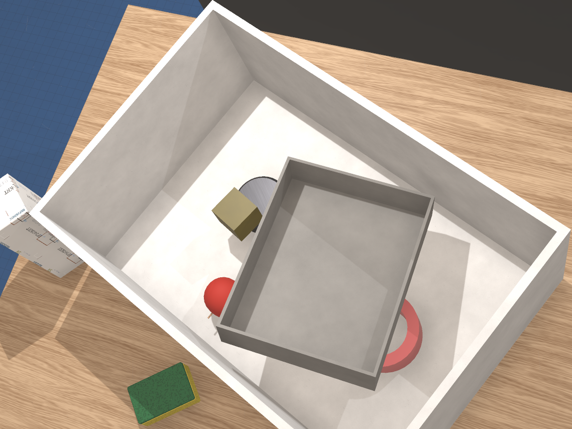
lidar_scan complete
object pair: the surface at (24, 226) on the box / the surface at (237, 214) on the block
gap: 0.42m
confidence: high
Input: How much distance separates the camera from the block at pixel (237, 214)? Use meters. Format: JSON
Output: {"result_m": 1.83}
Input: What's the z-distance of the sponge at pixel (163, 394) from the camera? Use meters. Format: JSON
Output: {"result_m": 1.83}
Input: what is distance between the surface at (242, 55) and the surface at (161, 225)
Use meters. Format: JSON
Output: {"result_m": 0.41}
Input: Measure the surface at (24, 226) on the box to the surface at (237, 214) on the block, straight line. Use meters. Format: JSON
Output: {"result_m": 0.42}
